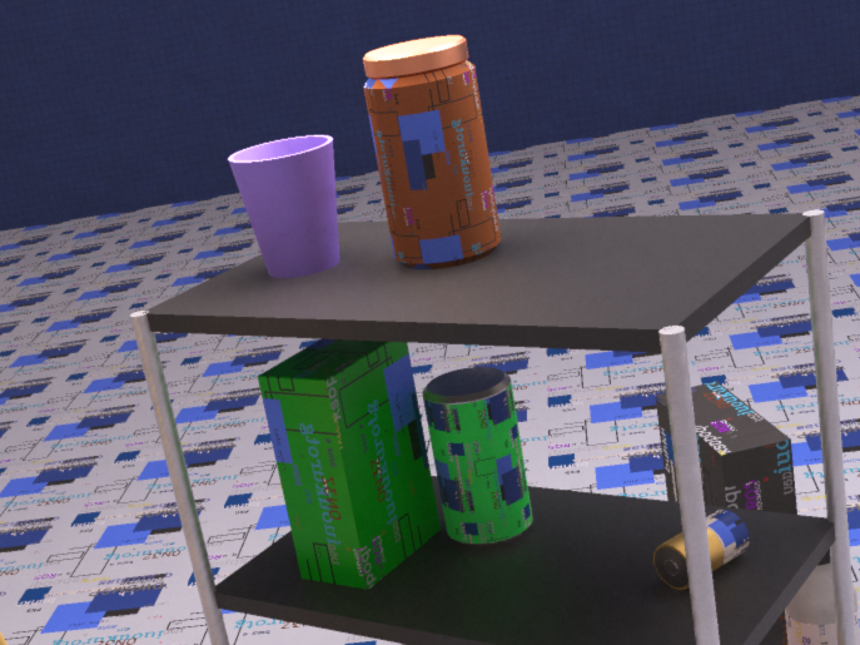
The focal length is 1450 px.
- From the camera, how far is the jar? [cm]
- 95.5 cm
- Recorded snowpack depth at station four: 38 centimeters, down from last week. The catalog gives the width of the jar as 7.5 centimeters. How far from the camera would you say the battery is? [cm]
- 97.6 cm
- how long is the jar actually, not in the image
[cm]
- 15.1 cm
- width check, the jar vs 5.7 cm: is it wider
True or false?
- True
